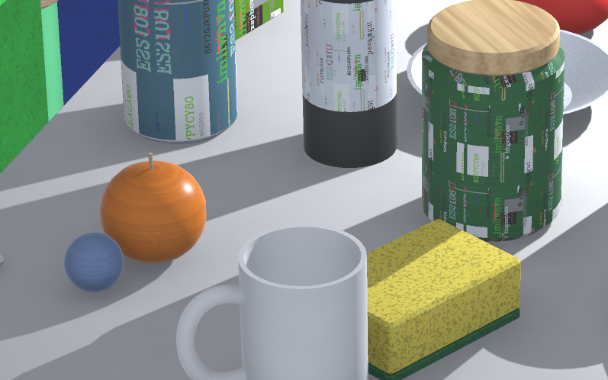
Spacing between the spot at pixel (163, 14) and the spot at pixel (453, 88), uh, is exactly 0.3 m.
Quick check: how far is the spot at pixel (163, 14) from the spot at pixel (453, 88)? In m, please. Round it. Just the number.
0.3
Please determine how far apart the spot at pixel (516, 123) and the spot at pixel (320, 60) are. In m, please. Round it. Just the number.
0.2
